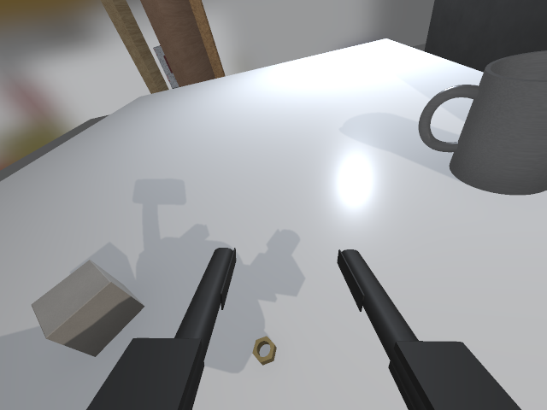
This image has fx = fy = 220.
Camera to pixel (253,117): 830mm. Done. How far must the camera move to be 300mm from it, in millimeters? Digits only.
530

